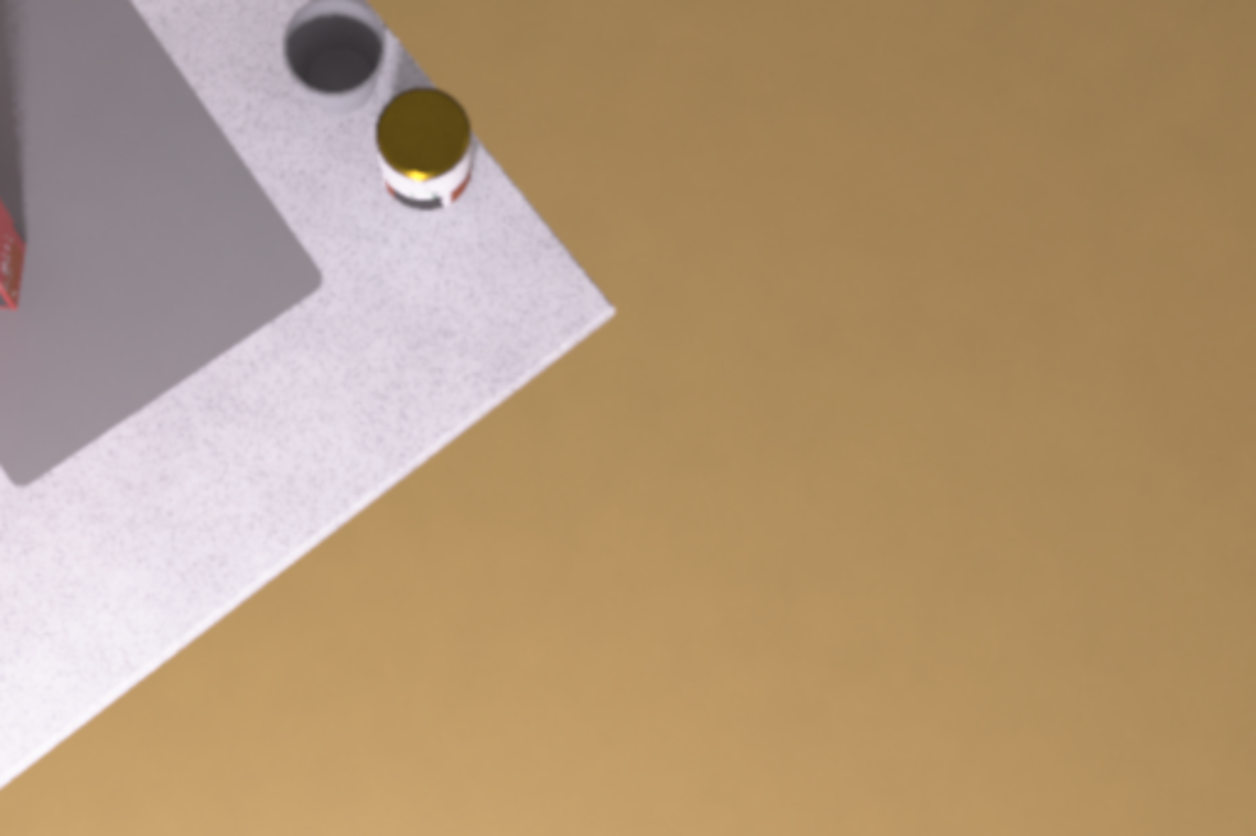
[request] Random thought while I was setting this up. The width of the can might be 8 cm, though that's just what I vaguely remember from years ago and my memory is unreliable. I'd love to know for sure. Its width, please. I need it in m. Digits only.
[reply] 0.07
